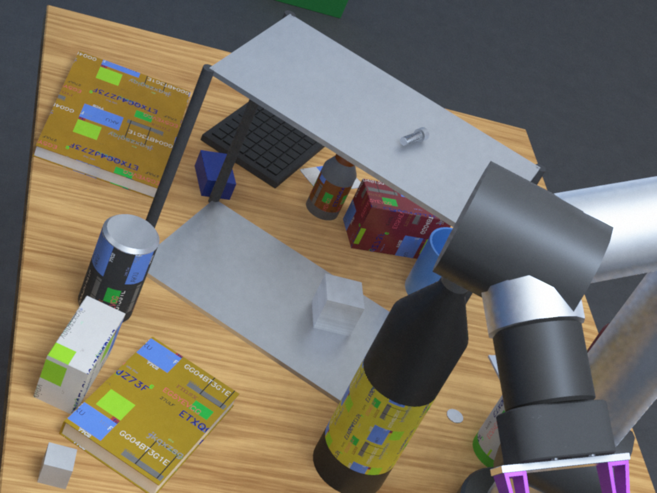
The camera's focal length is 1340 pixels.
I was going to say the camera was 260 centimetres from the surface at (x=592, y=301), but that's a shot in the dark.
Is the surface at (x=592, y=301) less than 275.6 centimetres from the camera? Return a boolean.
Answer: False
